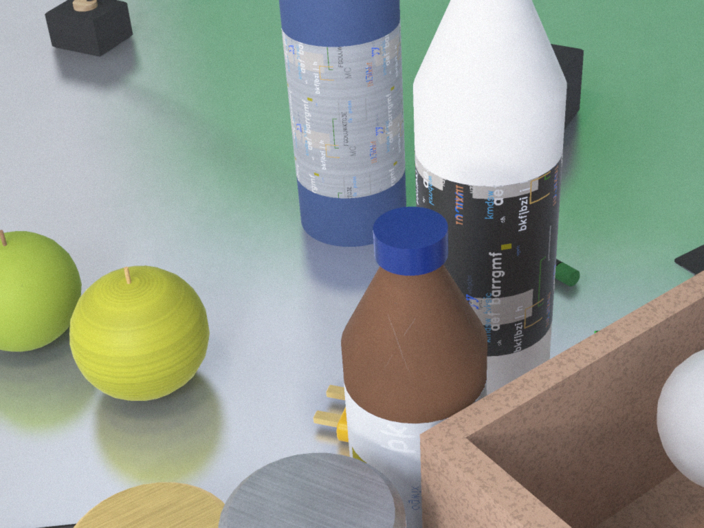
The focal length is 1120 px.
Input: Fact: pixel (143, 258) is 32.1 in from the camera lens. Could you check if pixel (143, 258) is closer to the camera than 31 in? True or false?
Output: False
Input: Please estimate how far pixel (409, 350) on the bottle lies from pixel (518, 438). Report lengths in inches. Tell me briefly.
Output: As the crow flies, pixel (409, 350) on the bottle to pixel (518, 438) is 2.7 in.
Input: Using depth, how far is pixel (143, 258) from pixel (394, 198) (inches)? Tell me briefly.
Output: The Euclidean distance from pixel (143, 258) to pixel (394, 198) measures 7.4 in.
